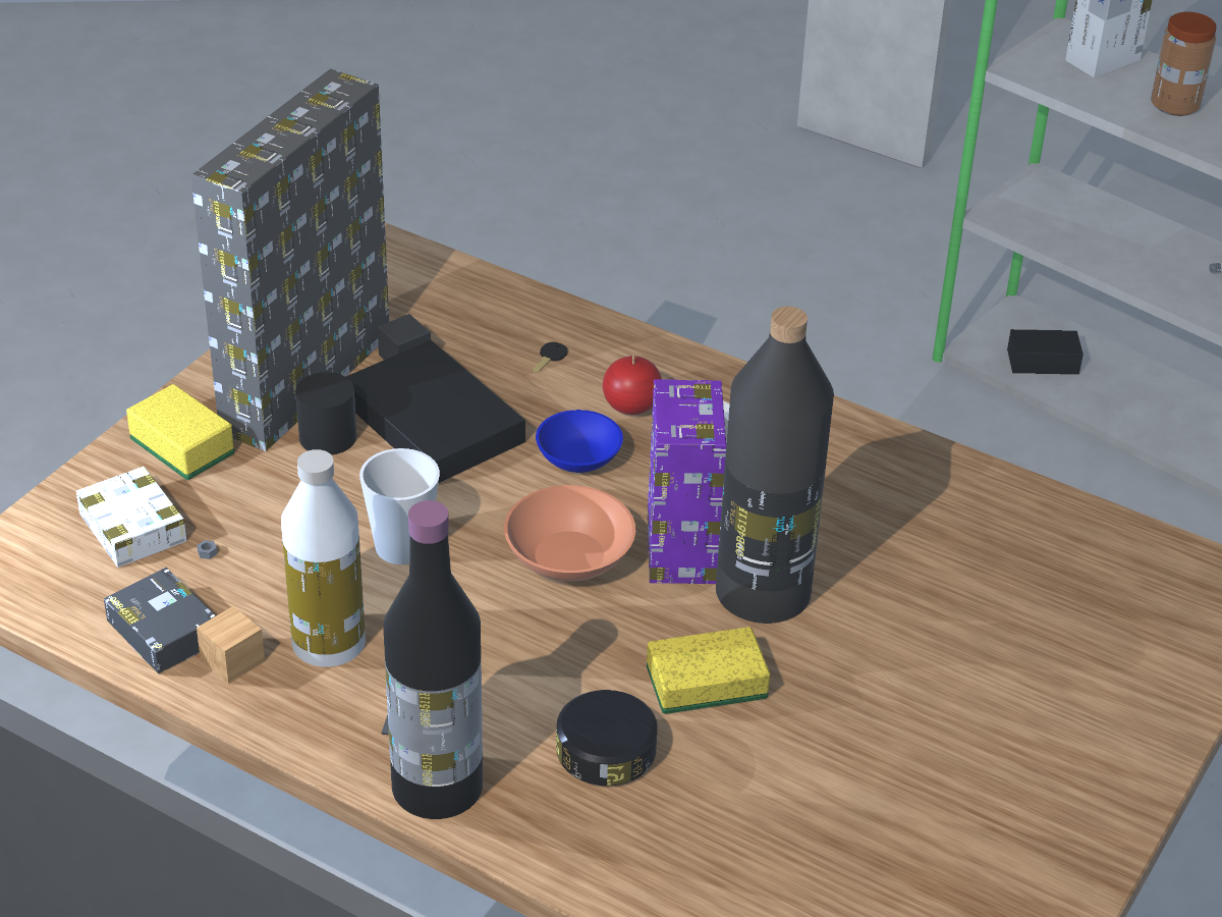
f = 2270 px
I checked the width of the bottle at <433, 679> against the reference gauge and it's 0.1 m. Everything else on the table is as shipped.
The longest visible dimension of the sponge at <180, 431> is 0.13 m.
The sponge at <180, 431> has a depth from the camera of 2.92 m.
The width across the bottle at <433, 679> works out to 0.1 m.
